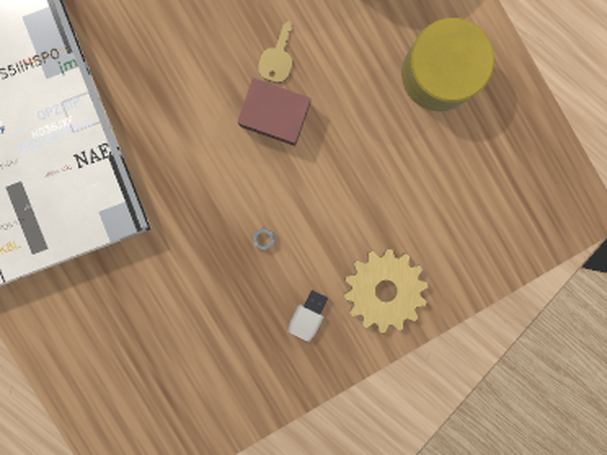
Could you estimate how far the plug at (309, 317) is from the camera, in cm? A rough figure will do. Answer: about 38 cm
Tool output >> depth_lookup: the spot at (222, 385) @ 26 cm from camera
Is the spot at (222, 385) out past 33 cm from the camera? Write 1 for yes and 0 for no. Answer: 0
